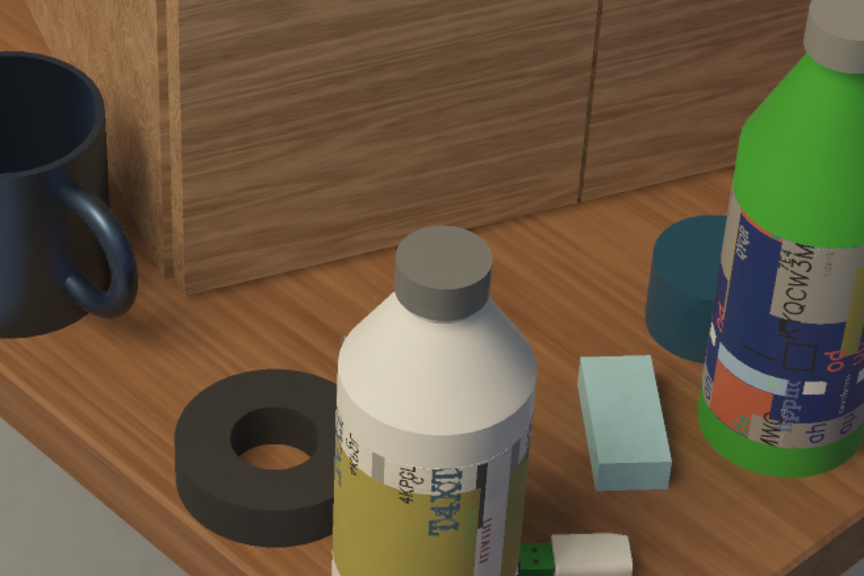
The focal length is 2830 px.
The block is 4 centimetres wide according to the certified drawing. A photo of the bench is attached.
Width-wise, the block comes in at 4 centimetres.
